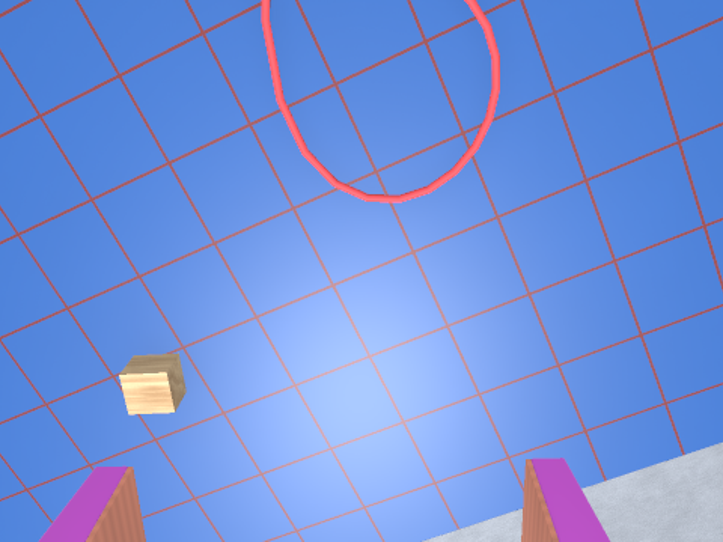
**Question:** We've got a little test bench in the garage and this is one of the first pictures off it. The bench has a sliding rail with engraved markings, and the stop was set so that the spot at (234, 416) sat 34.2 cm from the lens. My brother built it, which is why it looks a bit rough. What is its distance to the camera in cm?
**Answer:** Depth: 34.2 cm.

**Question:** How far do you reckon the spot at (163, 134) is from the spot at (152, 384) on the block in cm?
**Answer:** 11.3 cm

